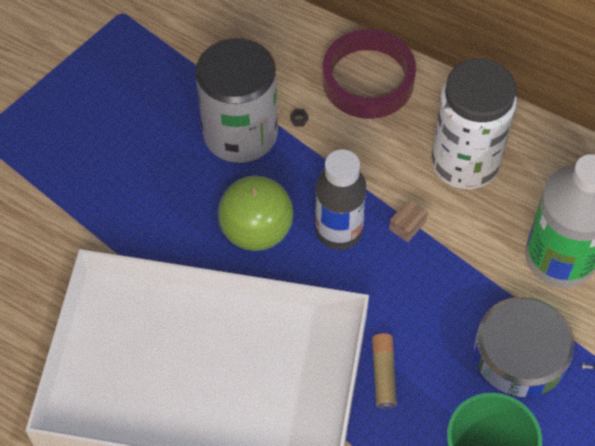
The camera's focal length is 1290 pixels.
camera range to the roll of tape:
132.1 cm
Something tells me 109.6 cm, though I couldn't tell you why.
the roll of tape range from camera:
132.1 cm
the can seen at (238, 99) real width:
7.2 cm
